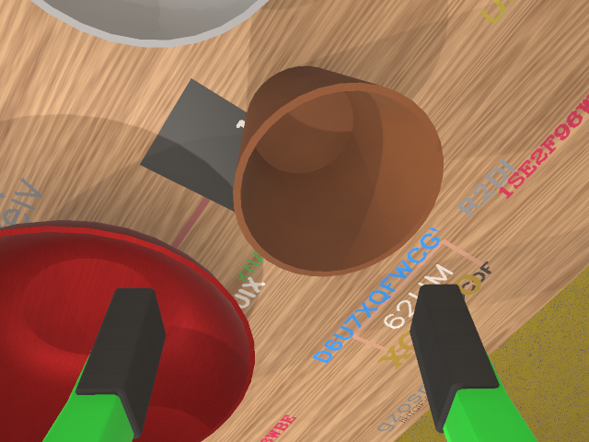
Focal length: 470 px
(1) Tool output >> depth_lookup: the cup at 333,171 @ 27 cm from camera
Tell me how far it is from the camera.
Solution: 27 cm from the camera.
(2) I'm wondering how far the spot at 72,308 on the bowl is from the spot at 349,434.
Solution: Straight line: 27.8 cm.
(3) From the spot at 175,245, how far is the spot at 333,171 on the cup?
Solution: I get 10.8 cm.
